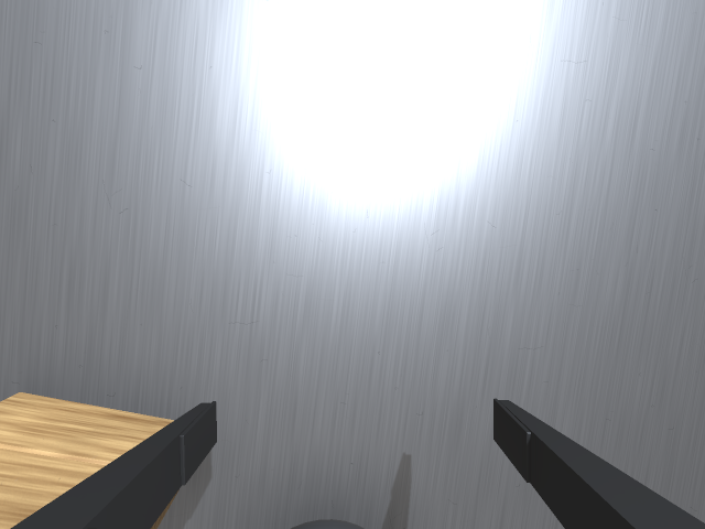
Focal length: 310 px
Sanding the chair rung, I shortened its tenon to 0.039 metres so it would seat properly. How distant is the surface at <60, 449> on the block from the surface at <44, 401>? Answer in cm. 4.4 centimeters
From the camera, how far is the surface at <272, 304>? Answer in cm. 18.5 centimeters
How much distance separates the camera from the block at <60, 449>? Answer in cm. 14.2 centimeters
